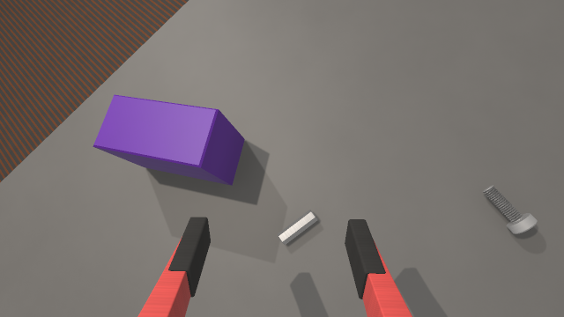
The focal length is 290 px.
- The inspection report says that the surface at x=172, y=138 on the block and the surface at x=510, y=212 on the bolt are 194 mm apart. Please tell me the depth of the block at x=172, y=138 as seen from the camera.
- 167 mm
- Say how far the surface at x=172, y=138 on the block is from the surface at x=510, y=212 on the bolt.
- 194 mm
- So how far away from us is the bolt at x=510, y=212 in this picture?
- 163 mm
